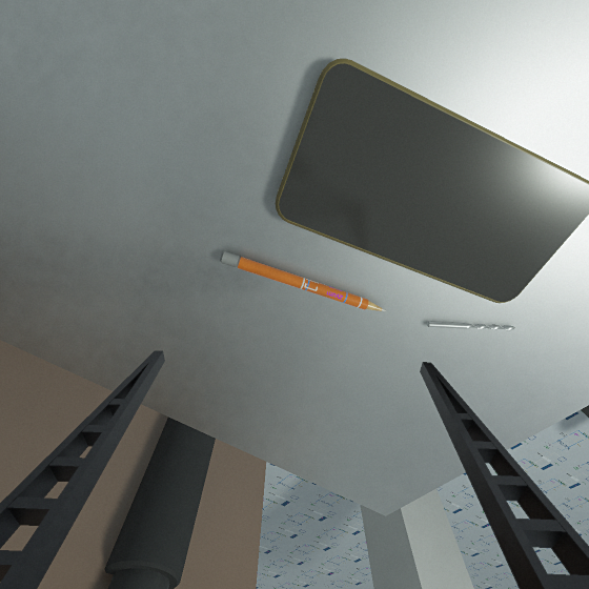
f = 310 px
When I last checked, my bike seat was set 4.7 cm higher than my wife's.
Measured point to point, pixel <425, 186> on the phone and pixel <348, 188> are 3.9 cm apart.
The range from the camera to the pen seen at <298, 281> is 18.7 cm.
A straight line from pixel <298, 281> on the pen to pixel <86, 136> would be 13 cm long.
